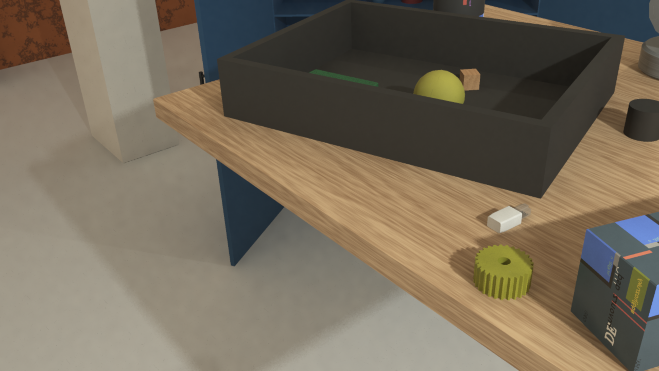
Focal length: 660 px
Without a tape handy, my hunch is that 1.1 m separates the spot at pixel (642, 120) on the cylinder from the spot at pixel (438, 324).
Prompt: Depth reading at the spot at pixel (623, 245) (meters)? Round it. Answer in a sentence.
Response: The camera is separated from the spot at pixel (623, 245) by 0.44 m.

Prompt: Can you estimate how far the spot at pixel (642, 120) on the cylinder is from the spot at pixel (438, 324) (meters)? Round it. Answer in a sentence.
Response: Between the spot at pixel (642, 120) on the cylinder and the spot at pixel (438, 324), the distance is 1.16 m.

